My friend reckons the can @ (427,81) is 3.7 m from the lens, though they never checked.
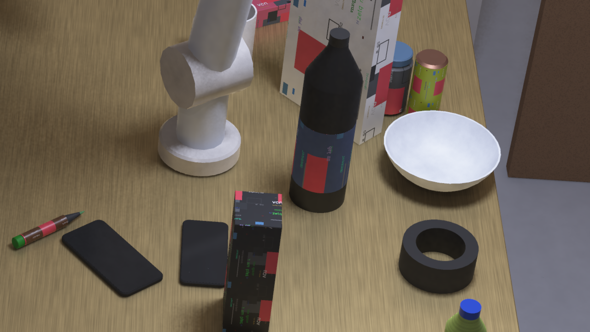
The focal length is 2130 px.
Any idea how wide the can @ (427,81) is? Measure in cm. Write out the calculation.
Distance from the camera ≈ 346.0 cm
Edges: (411, 80), (443, 86)
Size in pixels = sqrt((443 - 411)^2 + (86 - 80)^2) = 33 px
Physical size = distance from the camera * size in pixels / focal length = 346.0 * 33 / 2130 = 5.4 cm
